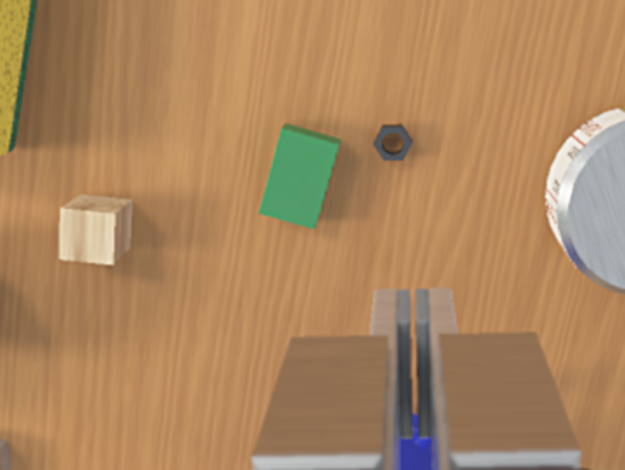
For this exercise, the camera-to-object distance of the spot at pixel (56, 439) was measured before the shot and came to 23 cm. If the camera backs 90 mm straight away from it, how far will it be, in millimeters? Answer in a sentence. That comes to 320 mm.
